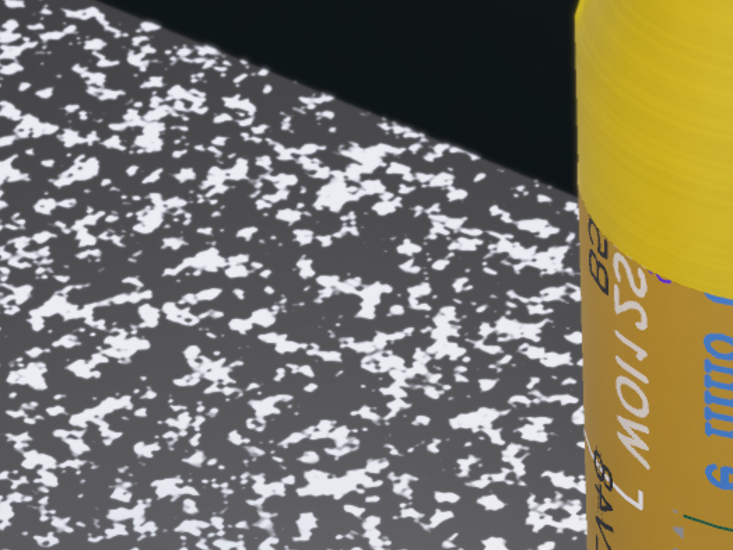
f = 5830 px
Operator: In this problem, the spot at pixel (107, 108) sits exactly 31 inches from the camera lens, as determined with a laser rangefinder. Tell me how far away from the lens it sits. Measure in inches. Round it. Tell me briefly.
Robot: It's 31 inches.
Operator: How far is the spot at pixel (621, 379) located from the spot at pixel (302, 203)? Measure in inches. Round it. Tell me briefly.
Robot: Straight line: 6 inches.
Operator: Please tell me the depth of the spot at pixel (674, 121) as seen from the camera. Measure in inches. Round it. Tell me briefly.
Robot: It's 23 inches away.
